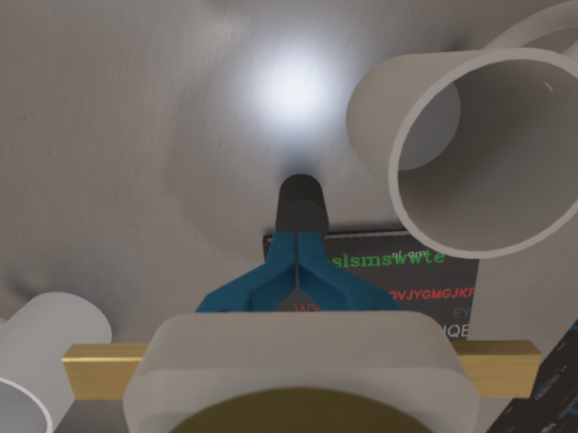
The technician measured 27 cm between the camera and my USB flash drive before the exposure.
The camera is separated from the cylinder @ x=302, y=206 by 19 cm.
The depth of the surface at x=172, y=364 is 6 cm.
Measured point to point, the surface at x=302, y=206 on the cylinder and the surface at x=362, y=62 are 9 cm apart.
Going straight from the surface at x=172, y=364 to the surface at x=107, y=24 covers 20 cm.
